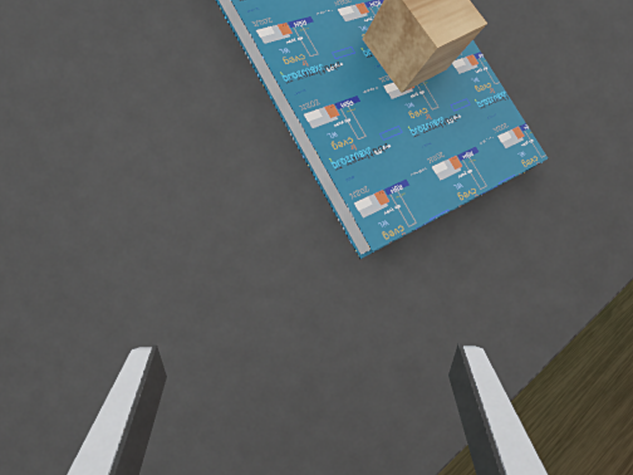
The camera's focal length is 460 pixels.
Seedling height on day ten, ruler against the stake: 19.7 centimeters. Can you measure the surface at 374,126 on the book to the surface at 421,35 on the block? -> Roughly 5.3 centimeters
